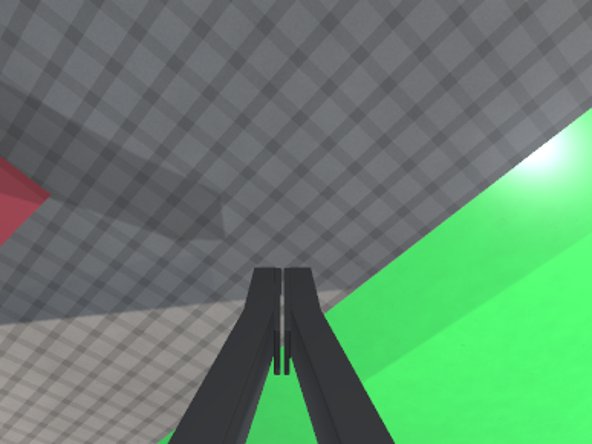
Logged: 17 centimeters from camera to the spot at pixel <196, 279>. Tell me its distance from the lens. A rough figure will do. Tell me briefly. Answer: The answer is 17 centimeters.
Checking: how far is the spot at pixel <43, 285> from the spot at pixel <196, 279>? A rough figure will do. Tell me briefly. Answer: It comes to 7 centimeters.
